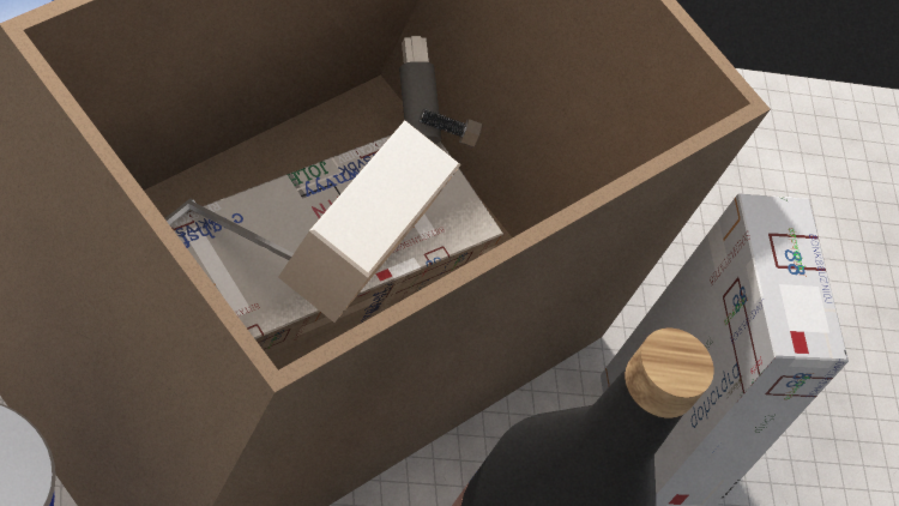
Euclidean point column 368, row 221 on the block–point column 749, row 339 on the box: 188 mm.
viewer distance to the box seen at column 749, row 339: 1109 mm.
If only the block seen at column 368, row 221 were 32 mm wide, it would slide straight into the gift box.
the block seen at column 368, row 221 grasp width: 34 mm.
